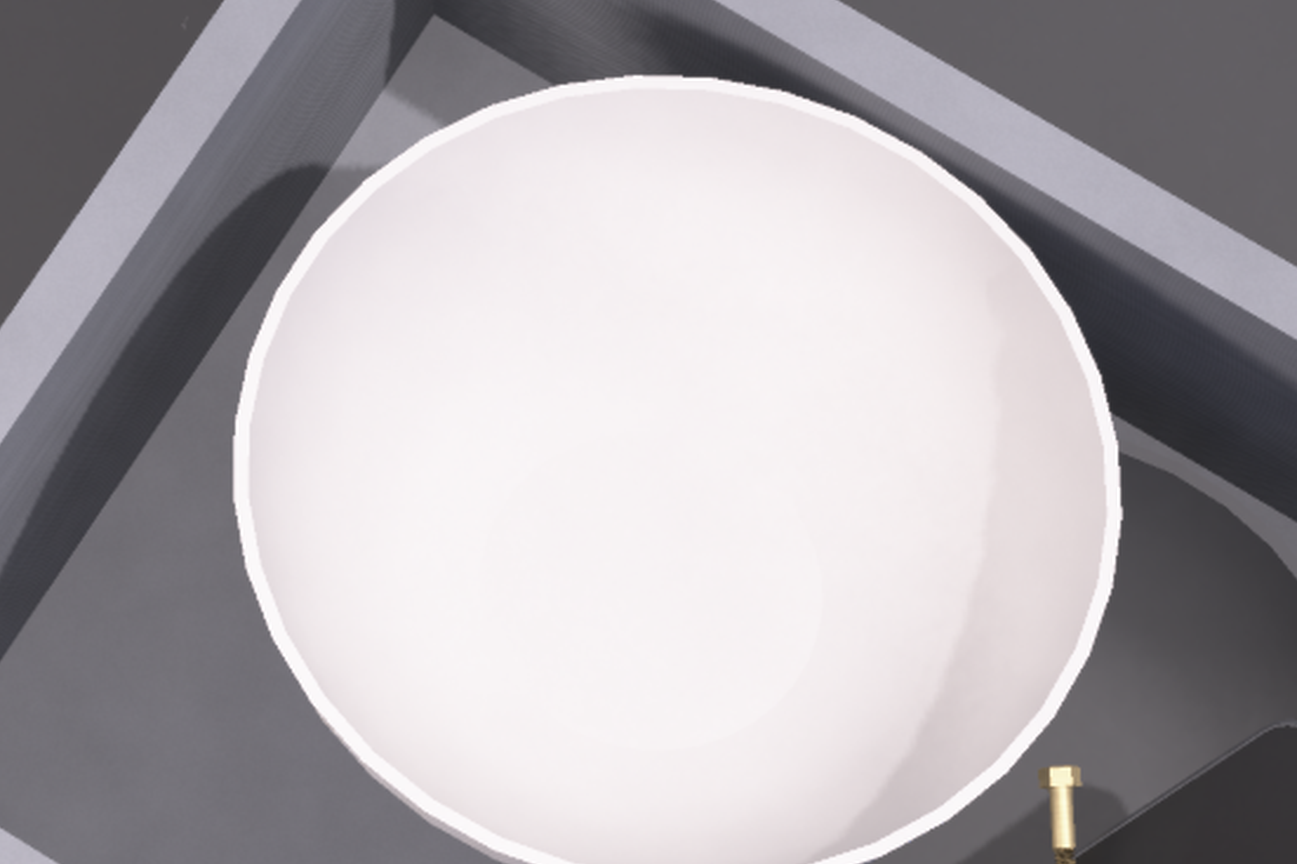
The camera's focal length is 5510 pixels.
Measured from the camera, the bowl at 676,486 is 1221 millimeters away.
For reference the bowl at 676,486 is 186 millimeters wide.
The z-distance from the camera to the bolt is 1173 millimeters.
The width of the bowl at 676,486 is 186 millimeters.
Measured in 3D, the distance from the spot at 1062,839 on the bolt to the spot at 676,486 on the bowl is 121 millimeters.
